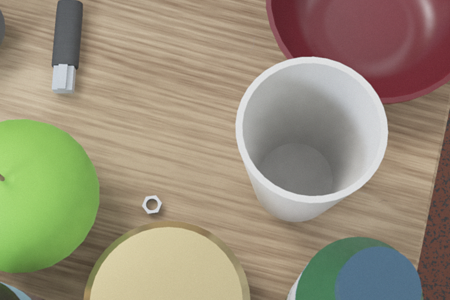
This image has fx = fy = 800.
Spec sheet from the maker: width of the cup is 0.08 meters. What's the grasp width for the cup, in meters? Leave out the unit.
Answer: 0.08
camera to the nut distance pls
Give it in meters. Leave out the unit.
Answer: 0.519
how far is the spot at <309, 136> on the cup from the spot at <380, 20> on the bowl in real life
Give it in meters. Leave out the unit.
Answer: 0.105
